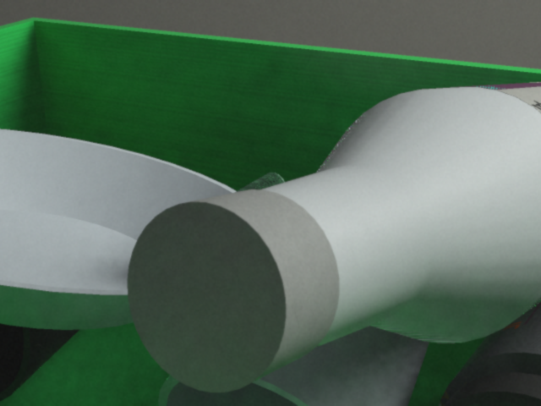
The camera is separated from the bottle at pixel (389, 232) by 176 millimetres.
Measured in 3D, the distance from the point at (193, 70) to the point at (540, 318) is 215 millimetres.
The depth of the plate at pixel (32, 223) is 347 millimetres.
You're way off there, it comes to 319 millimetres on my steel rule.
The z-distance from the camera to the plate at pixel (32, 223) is 319 millimetres.
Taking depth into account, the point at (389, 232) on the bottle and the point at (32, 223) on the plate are 184 millimetres apart.
